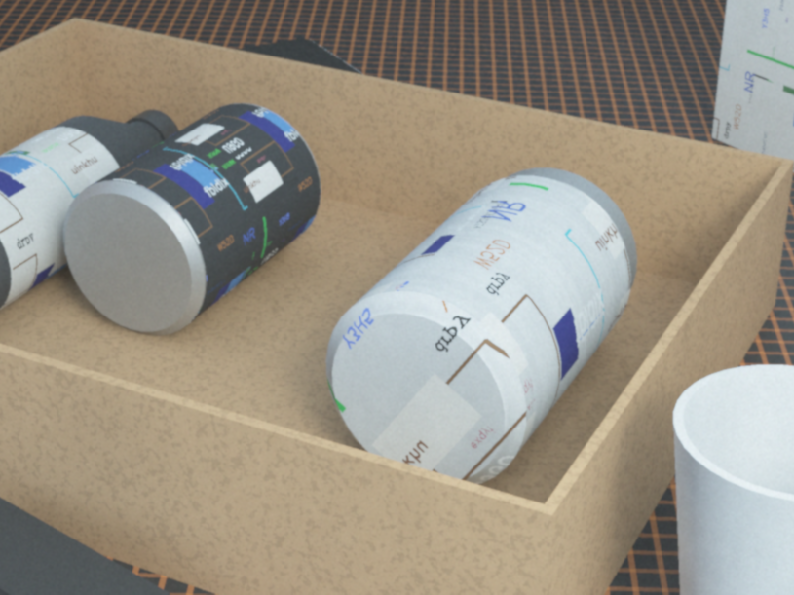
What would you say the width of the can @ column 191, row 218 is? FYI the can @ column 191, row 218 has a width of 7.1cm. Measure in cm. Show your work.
Real size = 7.1 cm (as stated)
There's nothing to calculate: the width is 7.1 cm.
